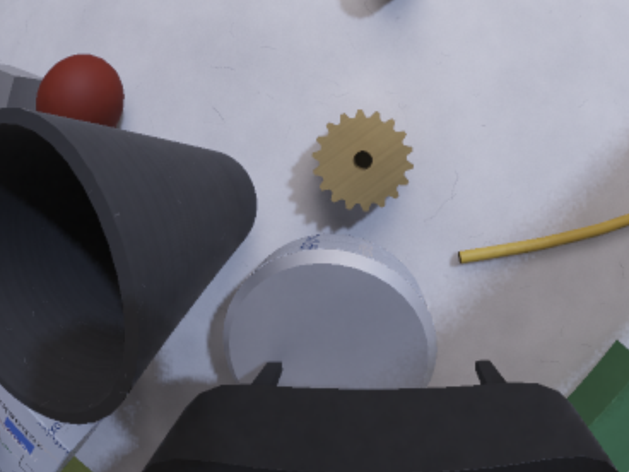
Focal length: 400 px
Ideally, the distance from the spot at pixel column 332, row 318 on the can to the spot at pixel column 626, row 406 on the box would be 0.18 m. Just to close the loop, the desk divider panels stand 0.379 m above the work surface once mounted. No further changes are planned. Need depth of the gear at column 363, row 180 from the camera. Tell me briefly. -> Somewhere near 0.144 m.
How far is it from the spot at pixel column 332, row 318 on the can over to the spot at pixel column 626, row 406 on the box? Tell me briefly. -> 0.157 m or so.
